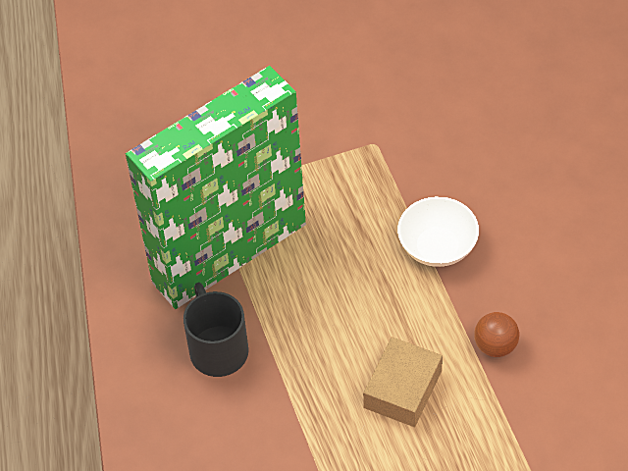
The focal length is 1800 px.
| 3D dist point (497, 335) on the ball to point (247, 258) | 0.35 meters. |
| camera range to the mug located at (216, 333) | 2.31 meters. |
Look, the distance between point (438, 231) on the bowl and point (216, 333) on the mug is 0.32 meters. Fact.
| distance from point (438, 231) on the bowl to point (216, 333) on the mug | 0.32 meters. |
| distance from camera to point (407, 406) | 2.14 meters. |
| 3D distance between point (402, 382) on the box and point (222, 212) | 0.3 meters. |
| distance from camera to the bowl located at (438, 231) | 2.33 meters. |
